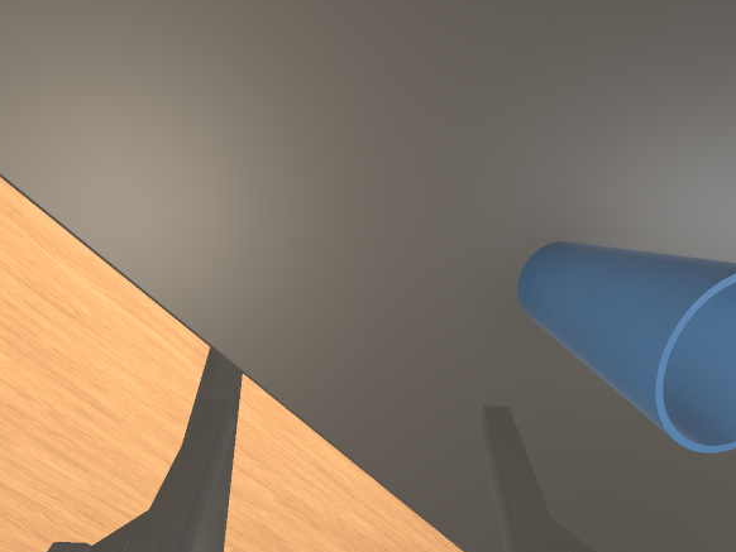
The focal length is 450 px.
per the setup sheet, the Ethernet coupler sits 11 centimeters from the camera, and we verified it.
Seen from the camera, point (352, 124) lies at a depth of 21.1 centimeters.
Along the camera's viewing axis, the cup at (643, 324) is 15.9 centimeters out.
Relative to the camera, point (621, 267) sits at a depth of 18.7 centimeters.
